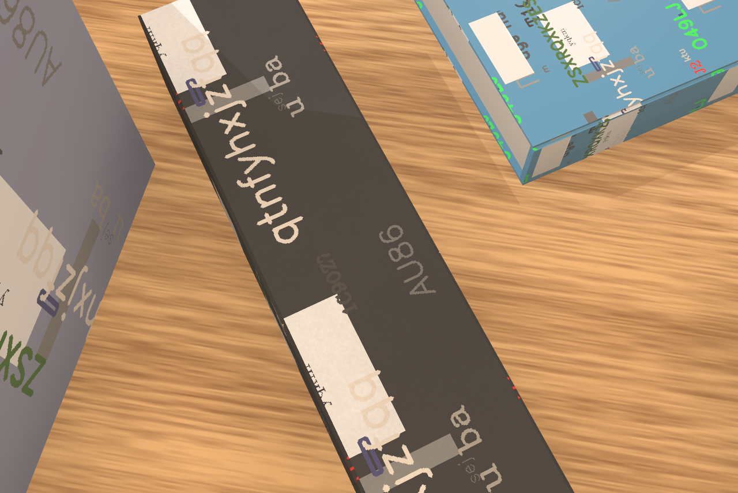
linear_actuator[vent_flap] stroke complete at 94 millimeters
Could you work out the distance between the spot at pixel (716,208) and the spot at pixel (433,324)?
103 millimeters
